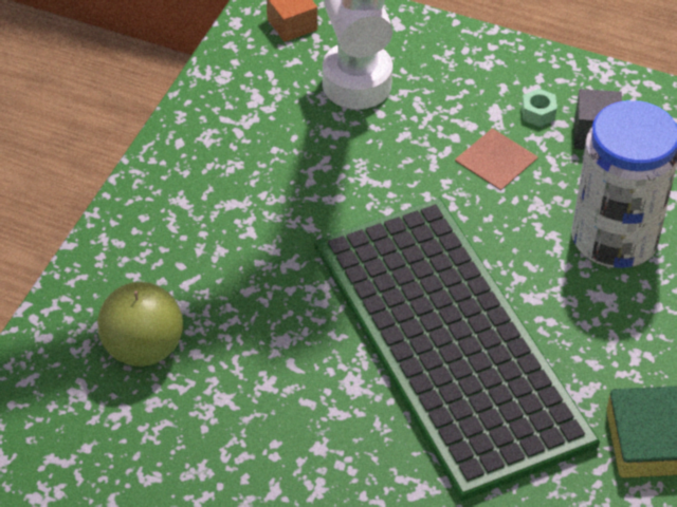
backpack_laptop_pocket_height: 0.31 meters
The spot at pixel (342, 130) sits 1.68 meters from the camera.
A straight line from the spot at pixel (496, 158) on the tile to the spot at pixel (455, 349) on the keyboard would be 0.25 meters long.
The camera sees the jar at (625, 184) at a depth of 1.48 meters.
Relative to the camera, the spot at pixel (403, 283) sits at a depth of 1.54 meters.
